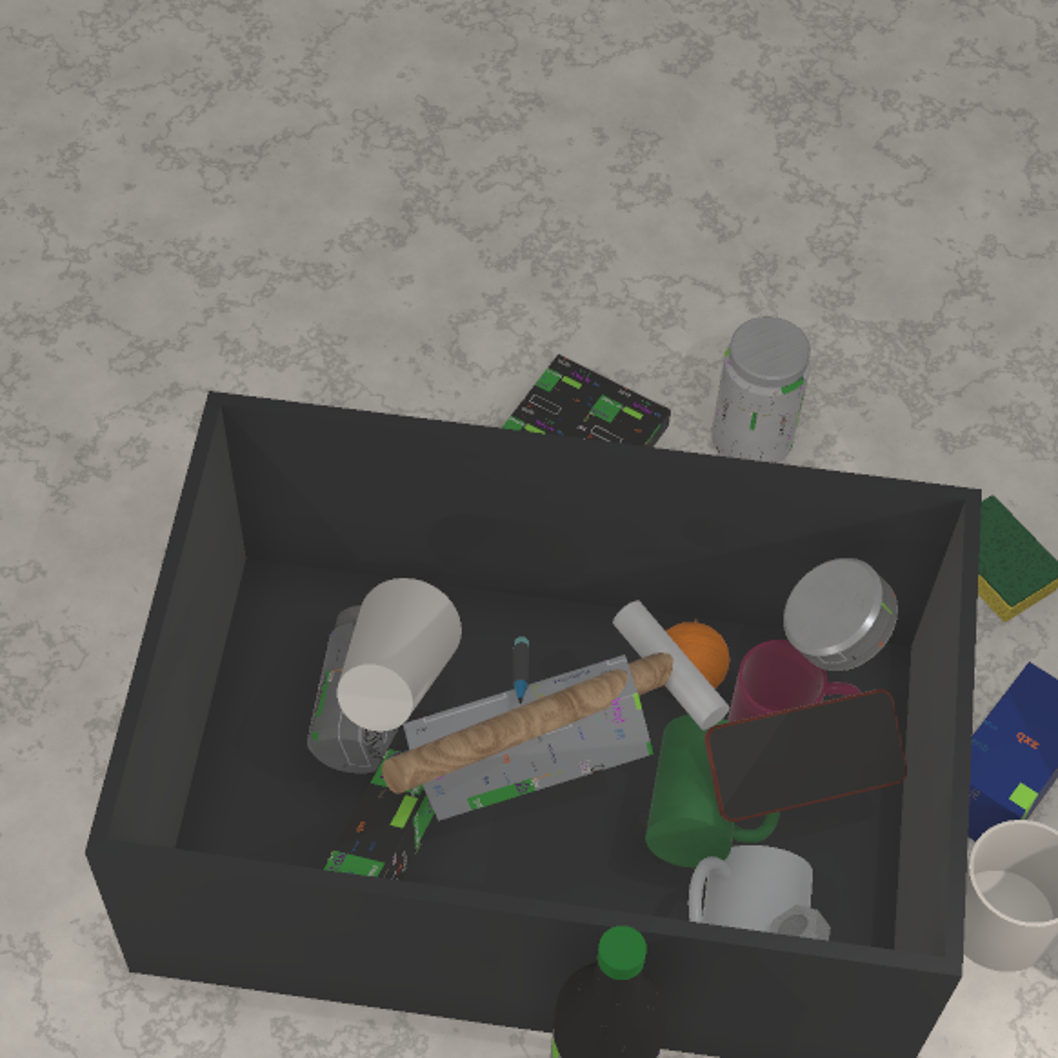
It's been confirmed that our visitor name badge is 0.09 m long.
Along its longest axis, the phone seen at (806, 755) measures 0.15 m.
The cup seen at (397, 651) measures 0.07 m across.
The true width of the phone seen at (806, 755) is 0.07 m.
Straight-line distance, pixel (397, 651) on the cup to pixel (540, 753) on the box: 0.13 m.
